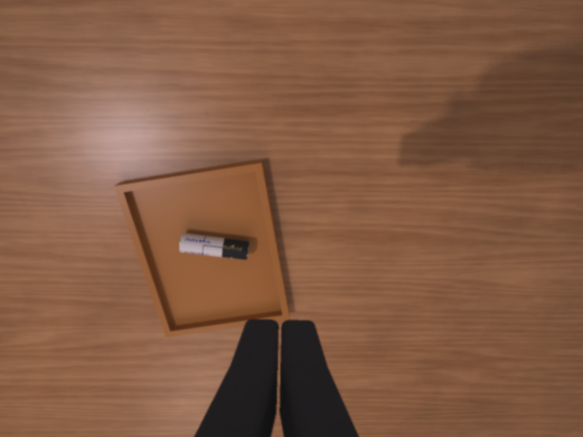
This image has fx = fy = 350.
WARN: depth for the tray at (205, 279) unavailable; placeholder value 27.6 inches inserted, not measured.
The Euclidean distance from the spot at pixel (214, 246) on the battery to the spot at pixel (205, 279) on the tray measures 1.6 inches.
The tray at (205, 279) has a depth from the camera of 11.2 inches.
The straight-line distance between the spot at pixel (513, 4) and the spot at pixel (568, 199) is 5.8 inches.
